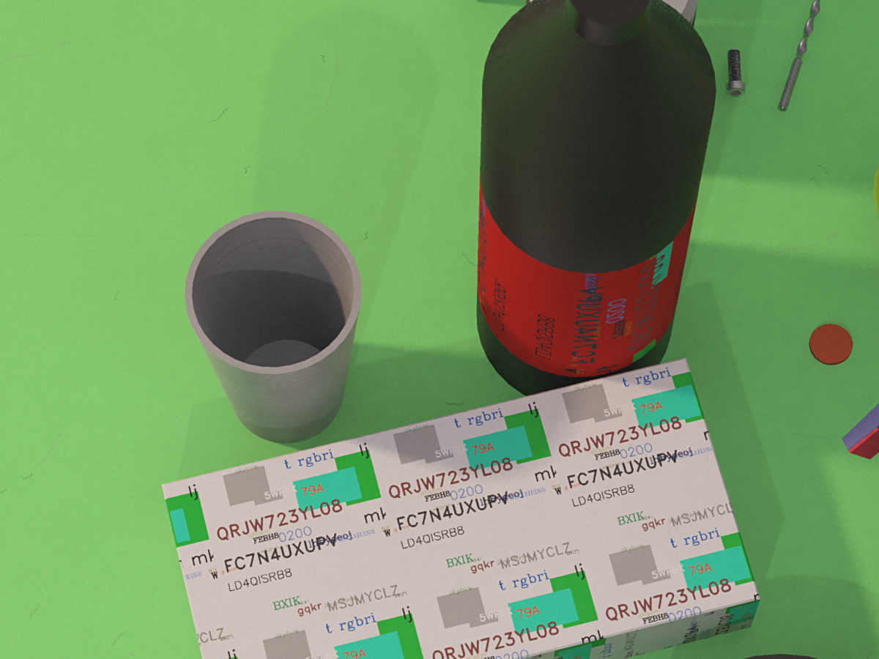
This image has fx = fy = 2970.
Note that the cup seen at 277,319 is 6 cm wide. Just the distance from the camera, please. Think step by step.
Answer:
True size = 6.0 cm (given)
Opposite edges: (209, 360), (360, 284)
Size in pixels = sqrt((360 - 209)^2 + (360 - 284)^2) = 169 px
Depth = focal length * true size / size in pixels = 2970 * 6.0 / 169 = 105.4 cm
